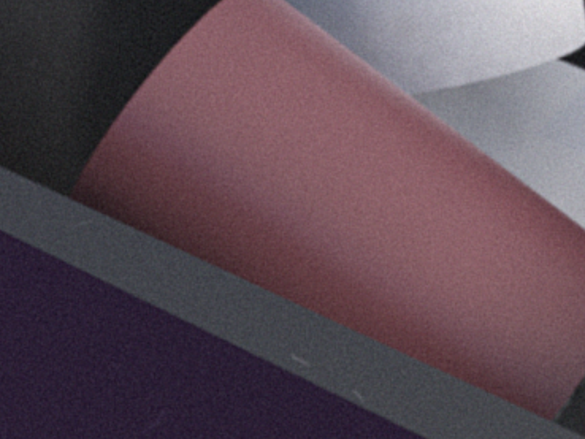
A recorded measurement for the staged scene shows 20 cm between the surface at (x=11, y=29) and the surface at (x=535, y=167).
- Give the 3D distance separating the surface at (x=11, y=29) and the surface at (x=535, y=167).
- 20 cm
